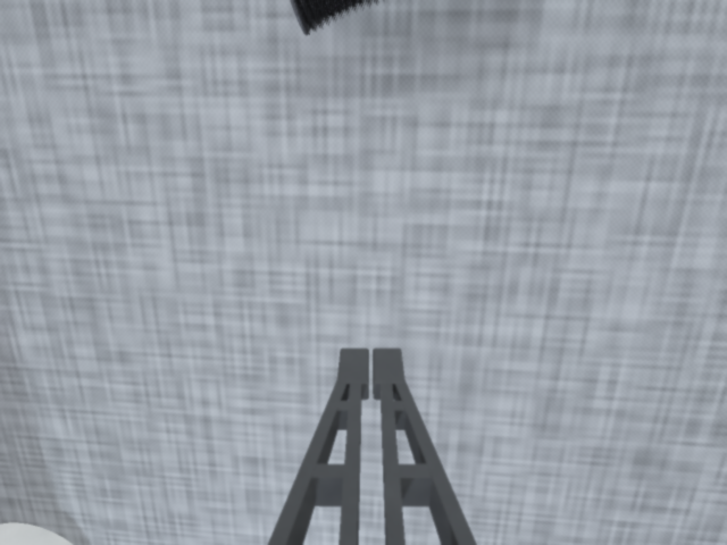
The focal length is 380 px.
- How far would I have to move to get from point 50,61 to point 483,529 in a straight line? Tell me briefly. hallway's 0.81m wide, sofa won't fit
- roughly 0.307m
